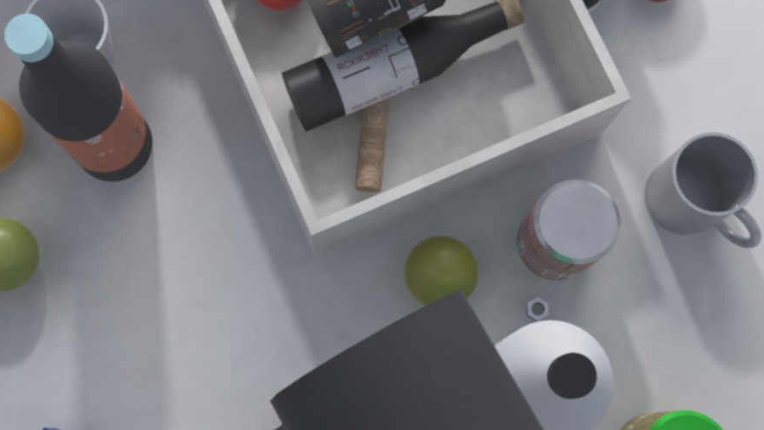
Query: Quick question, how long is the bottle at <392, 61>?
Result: 23.5 centimetres
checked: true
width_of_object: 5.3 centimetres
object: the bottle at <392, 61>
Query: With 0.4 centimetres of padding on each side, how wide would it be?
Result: 6.1 centimetres
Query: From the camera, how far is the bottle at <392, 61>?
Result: 99.4 centimetres
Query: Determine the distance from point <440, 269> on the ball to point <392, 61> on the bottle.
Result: 19 centimetres
